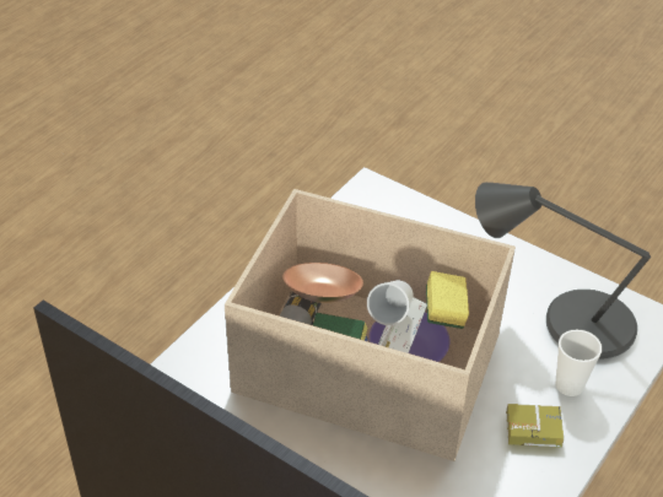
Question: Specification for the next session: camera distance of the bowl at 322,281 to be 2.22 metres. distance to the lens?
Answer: Roughly 1.93 metres.

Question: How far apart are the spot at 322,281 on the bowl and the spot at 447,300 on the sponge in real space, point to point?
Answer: Roughly 0.23 metres.

